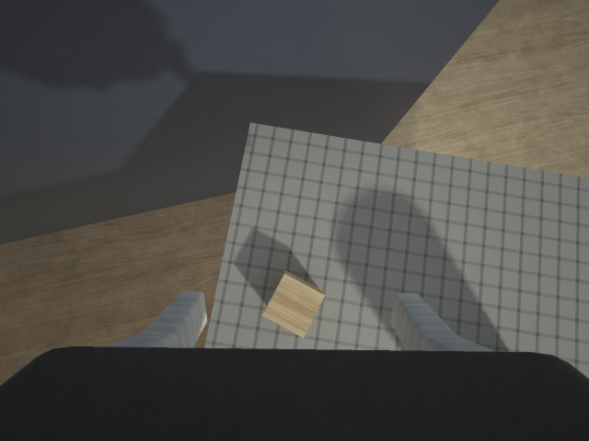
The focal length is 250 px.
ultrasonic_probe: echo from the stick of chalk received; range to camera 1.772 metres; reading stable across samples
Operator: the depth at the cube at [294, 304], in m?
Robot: 0.165 metres
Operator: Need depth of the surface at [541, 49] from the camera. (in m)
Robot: 1.003 metres
